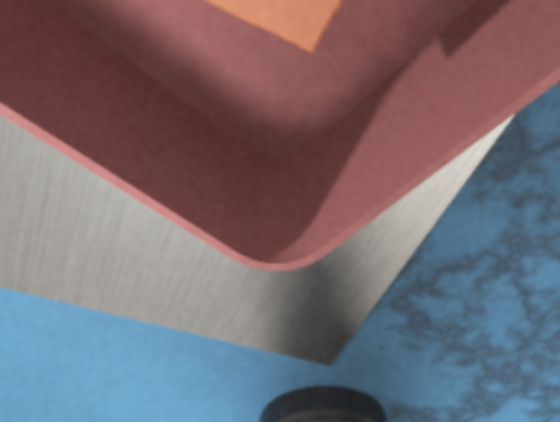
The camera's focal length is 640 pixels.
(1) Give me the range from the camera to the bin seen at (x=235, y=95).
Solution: 274 millimetres
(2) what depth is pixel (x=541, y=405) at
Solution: 433 millimetres
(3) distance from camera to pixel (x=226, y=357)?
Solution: 399 millimetres
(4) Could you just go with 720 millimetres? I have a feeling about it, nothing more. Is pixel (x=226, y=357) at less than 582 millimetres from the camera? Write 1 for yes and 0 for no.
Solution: 1
